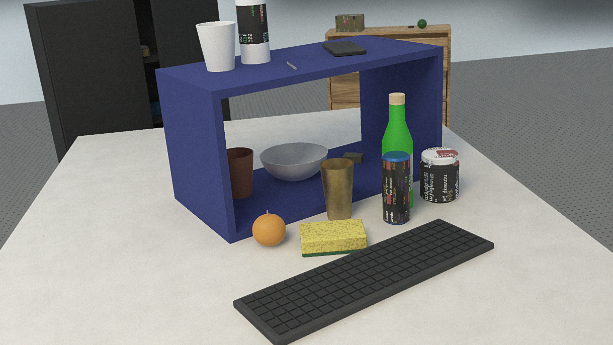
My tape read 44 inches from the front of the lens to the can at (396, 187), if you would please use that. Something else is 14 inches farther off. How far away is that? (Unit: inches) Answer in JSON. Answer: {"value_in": 58}
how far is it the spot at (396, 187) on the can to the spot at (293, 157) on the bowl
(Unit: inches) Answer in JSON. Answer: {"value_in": 15}
